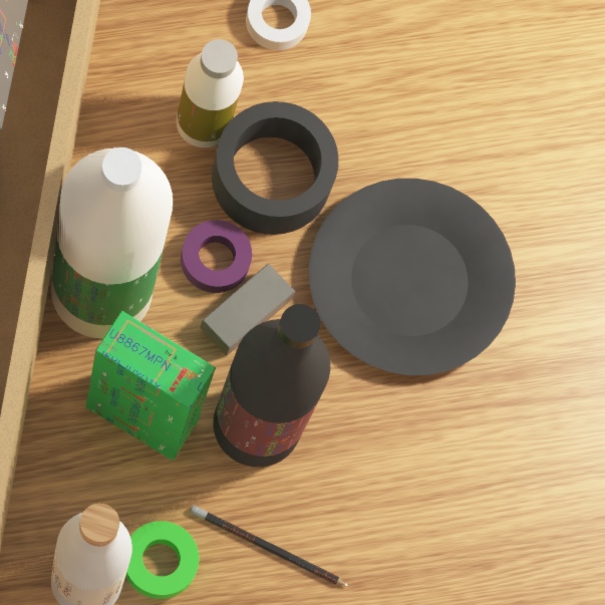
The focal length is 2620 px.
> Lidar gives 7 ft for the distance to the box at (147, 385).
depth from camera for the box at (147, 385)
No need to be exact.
7 ft
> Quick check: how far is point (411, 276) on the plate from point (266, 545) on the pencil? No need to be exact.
Approximately 1 ft
